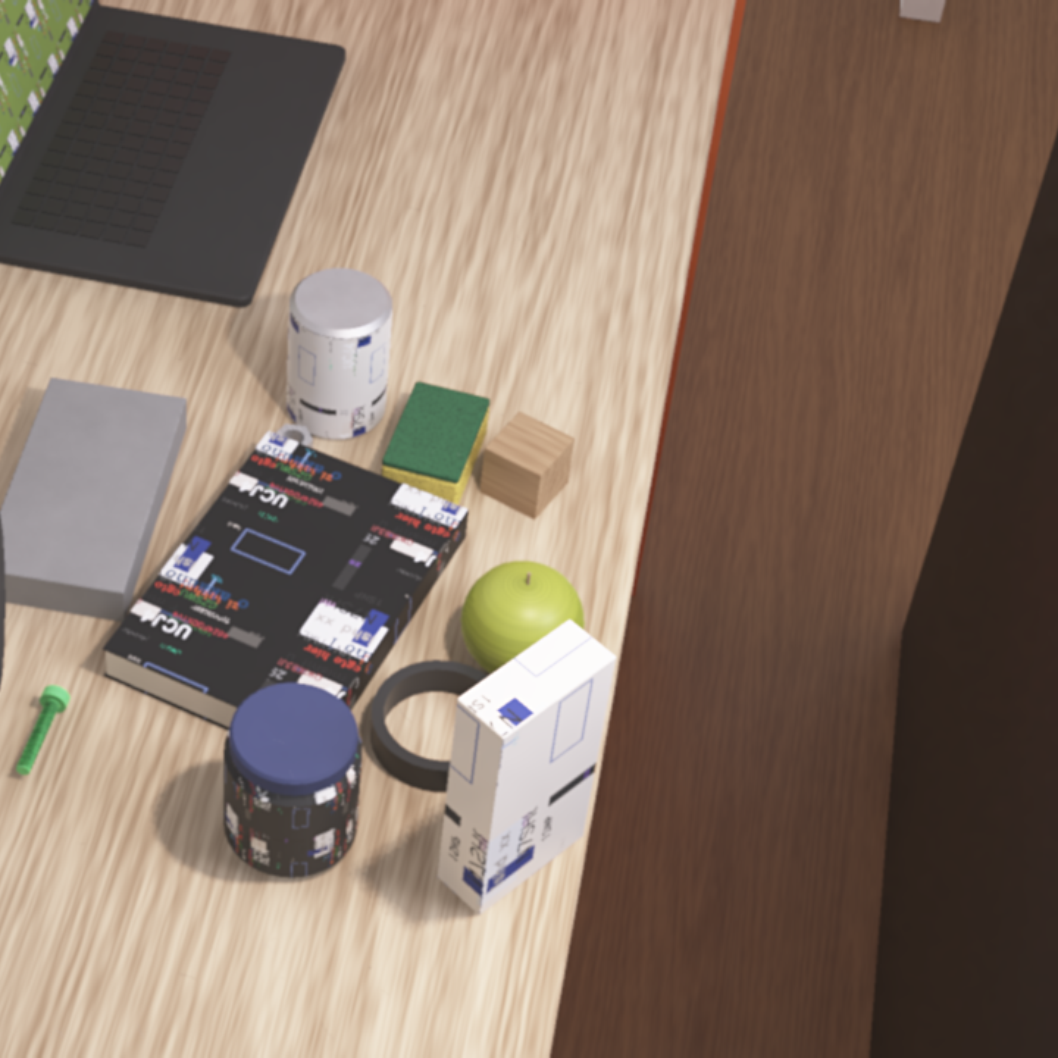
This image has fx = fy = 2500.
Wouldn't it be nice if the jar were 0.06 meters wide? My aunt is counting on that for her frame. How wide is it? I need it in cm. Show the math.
Distance ≈ 153.4 cm
Endpoints: (224, 779), (359, 779)
Size in the image = 359 - 224 = 135 px
Real size = distance * size in the image / focal length = 153.4 * 135 / 2500 = 8.3 cm
